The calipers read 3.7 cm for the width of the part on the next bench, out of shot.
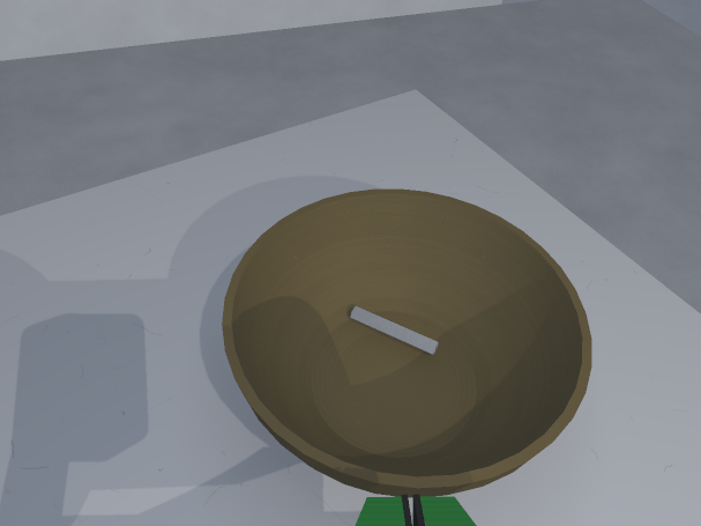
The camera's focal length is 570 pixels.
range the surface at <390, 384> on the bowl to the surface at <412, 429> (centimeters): 2
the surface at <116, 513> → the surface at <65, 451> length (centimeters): 3.1
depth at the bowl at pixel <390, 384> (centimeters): 22
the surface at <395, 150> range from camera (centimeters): 33
